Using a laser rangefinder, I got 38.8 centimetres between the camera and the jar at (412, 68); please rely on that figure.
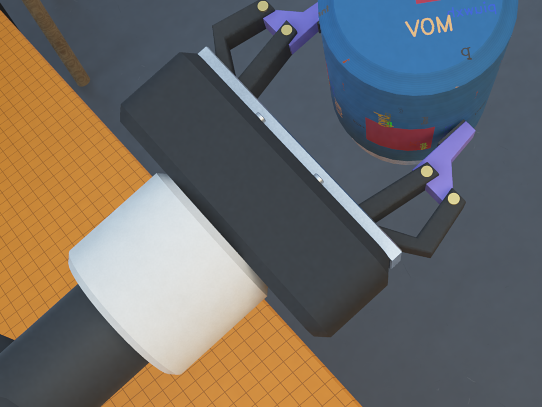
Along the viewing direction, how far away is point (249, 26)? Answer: It's 47.3 centimetres away.
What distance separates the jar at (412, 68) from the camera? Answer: The depth is 38.8 centimetres.
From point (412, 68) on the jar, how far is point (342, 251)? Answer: It comes to 9 centimetres.
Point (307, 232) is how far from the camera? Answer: 41.9 centimetres.
